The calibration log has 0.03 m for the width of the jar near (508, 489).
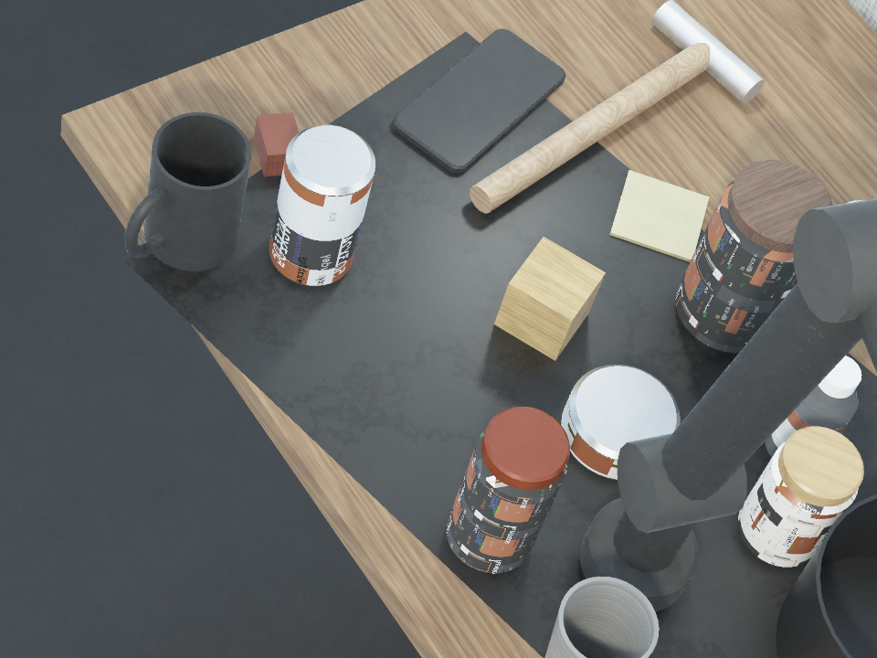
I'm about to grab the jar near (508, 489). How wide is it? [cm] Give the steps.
Actual size ~ 3.0 cm, as given
So the width is 3.0 cm.
